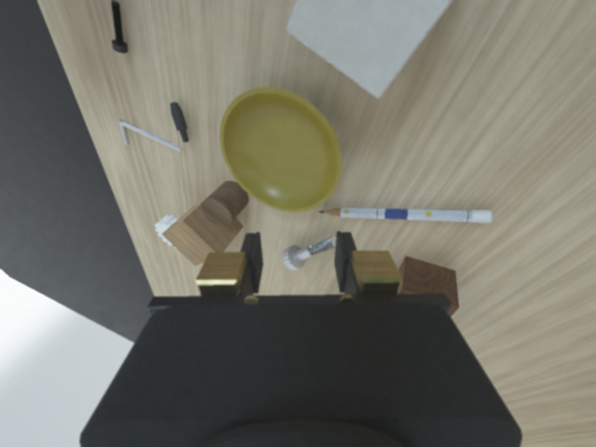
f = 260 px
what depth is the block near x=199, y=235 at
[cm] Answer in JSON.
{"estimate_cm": 23.4}

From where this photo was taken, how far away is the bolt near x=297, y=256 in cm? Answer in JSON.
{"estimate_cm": 24.8}

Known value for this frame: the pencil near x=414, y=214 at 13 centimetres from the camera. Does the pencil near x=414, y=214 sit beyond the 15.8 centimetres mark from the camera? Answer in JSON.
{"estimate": false}

